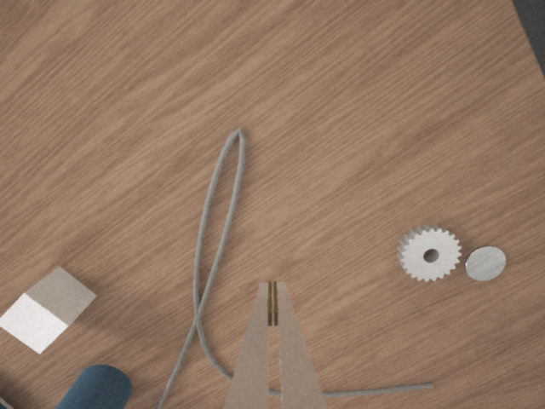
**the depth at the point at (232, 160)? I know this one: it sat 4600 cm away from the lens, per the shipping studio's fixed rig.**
That 4600 cm doesn't fit this picture. I'd estimate 17.8 cm.

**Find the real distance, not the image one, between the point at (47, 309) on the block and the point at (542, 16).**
~128.5 cm.

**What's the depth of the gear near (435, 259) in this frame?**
~18.7 cm.

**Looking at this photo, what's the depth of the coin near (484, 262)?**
~19.3 cm.

